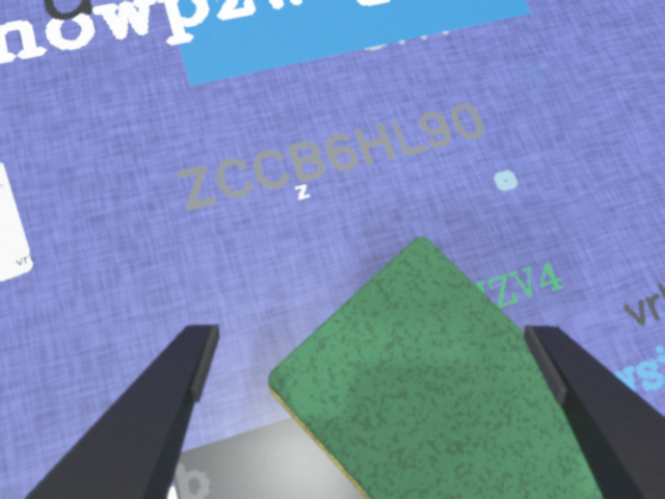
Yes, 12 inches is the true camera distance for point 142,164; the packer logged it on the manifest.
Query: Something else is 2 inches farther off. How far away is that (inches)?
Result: 14 inches.
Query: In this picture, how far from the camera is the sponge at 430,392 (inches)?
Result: 9.8 inches.
